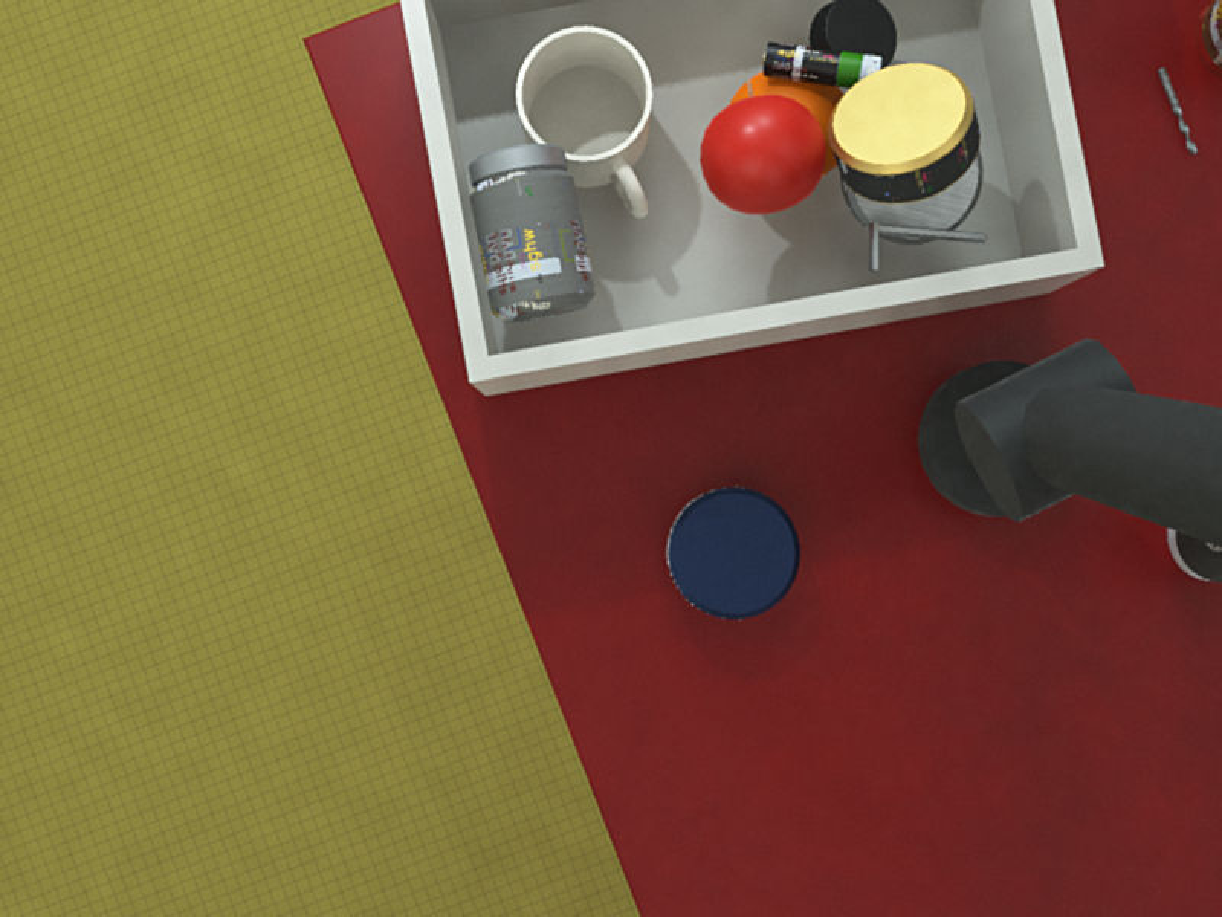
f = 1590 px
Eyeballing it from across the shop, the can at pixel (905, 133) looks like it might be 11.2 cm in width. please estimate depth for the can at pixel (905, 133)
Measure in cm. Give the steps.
Actual size ≈ 8.3 cm
Edges: (834, 157), (975, 110)
Apparent size = sqrt((975 - 834)^2 + (157 - 110)^2) = 149 px
Distance from the camera = focal length * actual size / apparent size = 1590 * 8.3 / 149 = 88.6 cm
